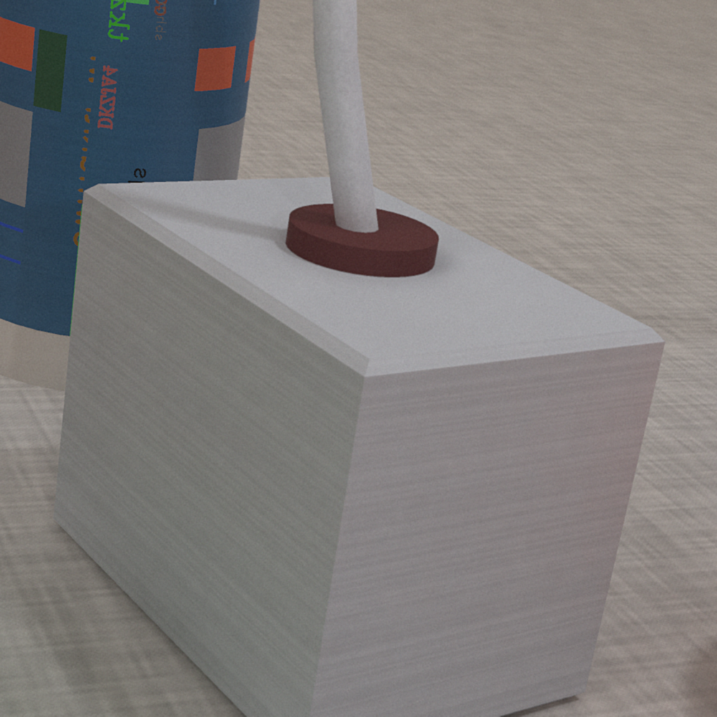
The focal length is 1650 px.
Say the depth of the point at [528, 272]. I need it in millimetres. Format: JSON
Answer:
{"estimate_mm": 311}
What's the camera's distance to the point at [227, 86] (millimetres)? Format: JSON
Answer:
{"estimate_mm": 410}
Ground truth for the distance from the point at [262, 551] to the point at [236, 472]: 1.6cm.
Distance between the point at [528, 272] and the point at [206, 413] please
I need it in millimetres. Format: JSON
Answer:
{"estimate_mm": 73}
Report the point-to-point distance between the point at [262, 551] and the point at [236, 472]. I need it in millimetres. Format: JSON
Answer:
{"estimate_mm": 16}
